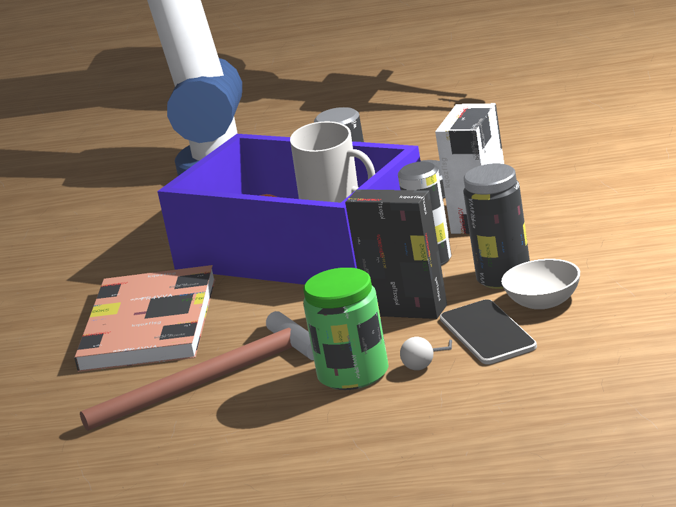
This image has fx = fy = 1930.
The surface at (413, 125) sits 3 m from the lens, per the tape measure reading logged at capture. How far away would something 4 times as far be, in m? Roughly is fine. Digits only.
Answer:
12
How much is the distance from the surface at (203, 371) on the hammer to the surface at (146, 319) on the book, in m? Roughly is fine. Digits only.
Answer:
0.2
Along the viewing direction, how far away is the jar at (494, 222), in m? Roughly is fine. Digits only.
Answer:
2.4
